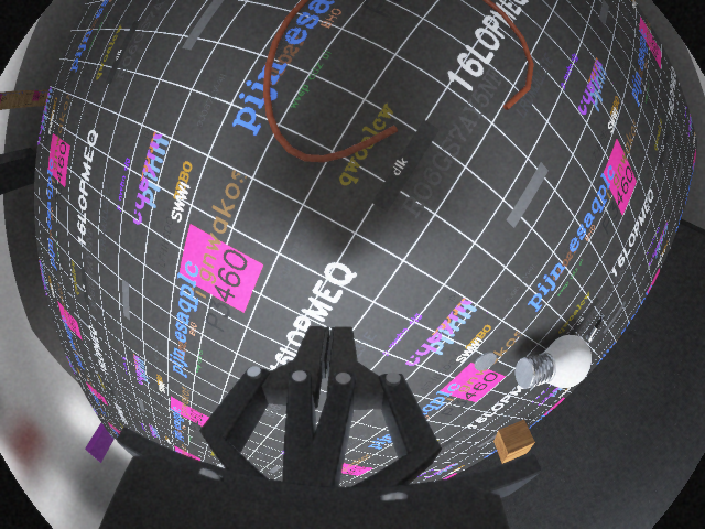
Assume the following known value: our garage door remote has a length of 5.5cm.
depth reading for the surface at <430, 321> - 15.3cm
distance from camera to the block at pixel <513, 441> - 20.4cm
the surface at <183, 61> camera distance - 8.5cm
